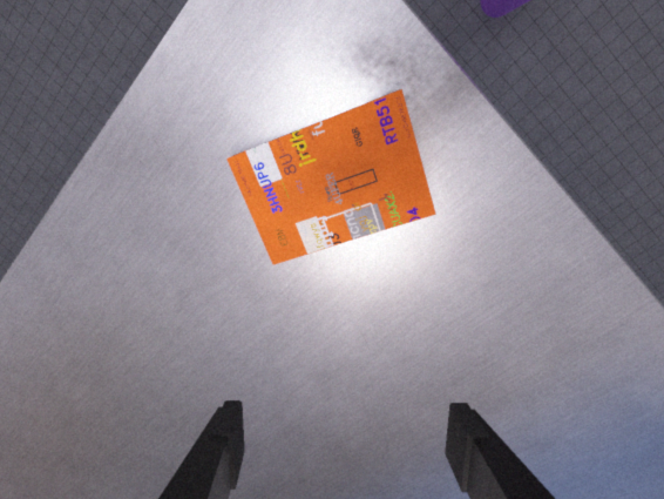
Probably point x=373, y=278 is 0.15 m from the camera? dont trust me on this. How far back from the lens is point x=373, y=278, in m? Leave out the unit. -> 0.45
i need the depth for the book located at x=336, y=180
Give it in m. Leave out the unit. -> 0.389
